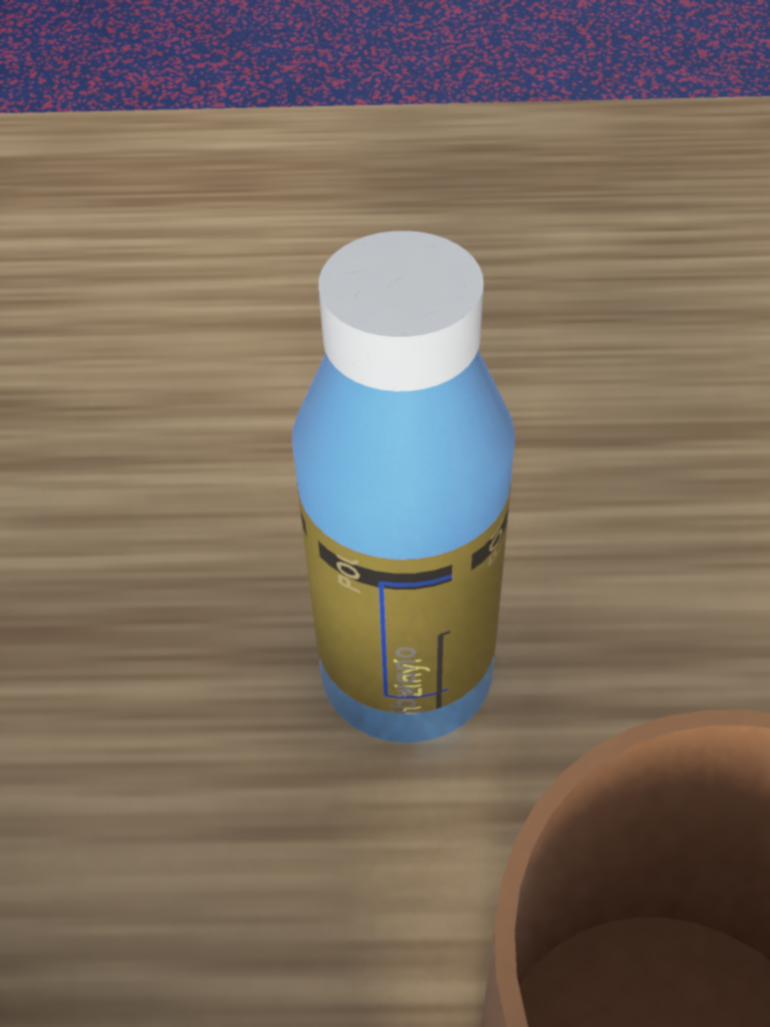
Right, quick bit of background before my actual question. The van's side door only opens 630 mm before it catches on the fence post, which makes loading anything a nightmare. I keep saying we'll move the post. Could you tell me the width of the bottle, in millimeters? 44 mm
